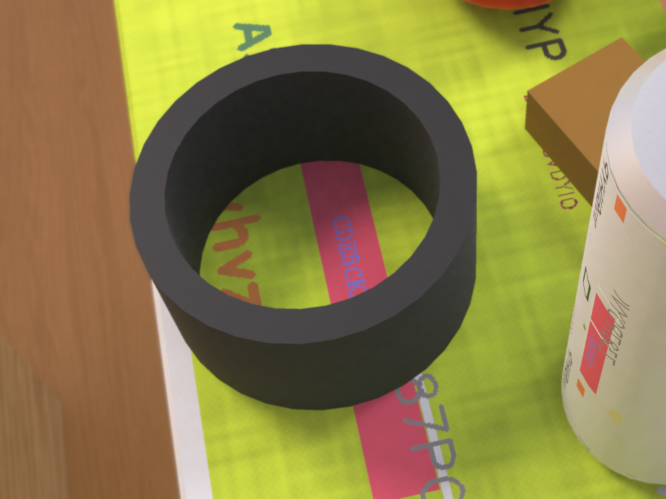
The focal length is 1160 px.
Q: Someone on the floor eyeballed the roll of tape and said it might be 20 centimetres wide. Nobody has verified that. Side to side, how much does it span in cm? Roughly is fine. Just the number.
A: 9
